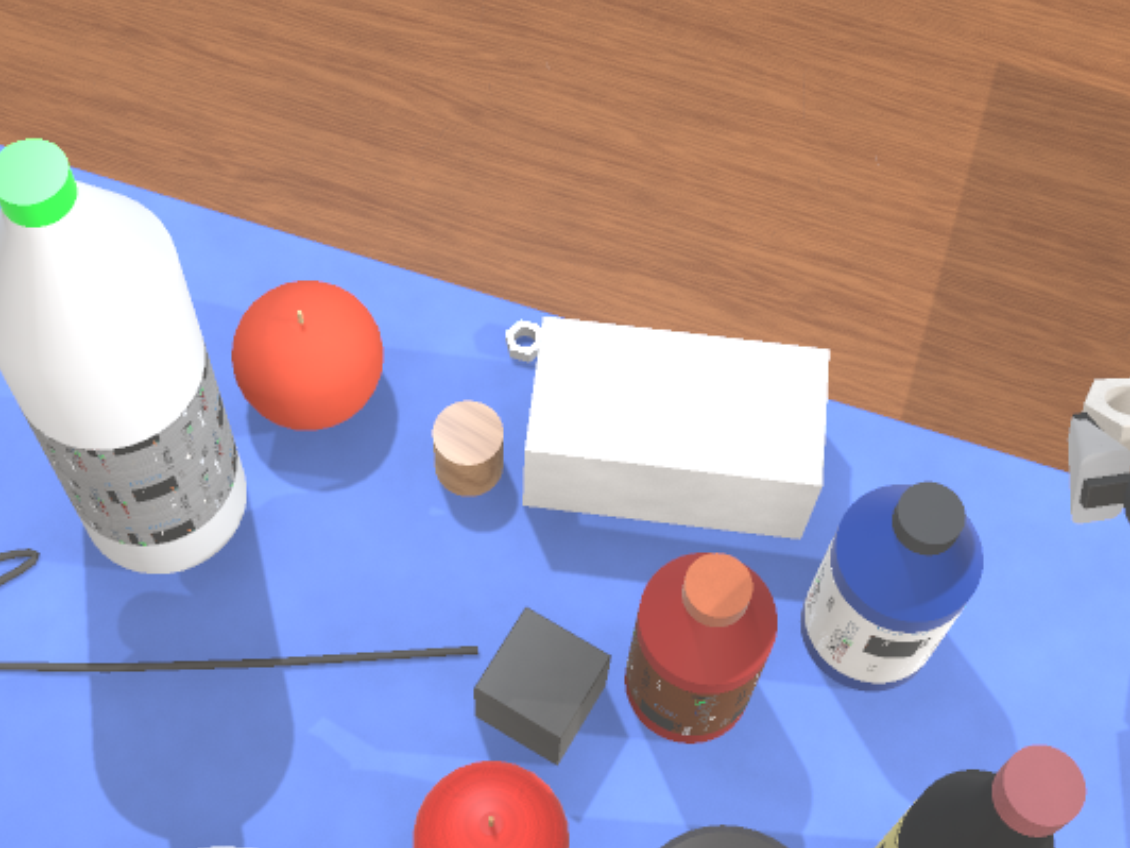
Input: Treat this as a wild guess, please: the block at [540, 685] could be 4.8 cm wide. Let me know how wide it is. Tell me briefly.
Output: About 5.2 cm across.
